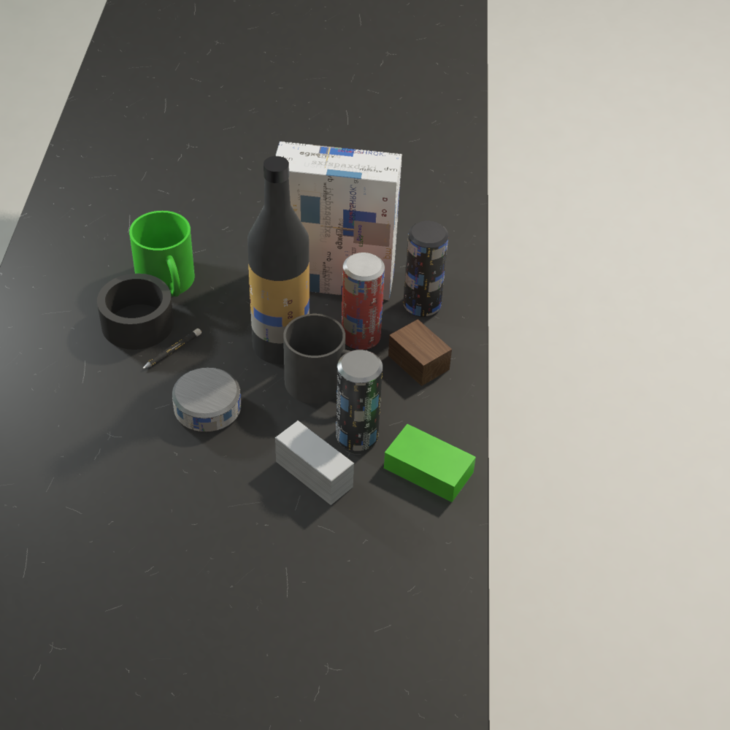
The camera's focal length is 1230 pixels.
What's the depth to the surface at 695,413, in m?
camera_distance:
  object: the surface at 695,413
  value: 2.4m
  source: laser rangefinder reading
2.4
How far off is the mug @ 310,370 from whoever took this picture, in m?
1.4
